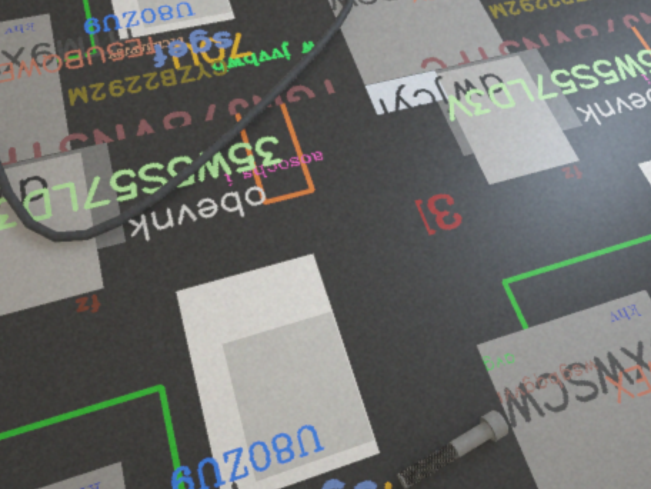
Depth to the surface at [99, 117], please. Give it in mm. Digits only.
249
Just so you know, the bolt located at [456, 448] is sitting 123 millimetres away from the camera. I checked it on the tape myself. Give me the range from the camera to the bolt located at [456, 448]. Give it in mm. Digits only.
123
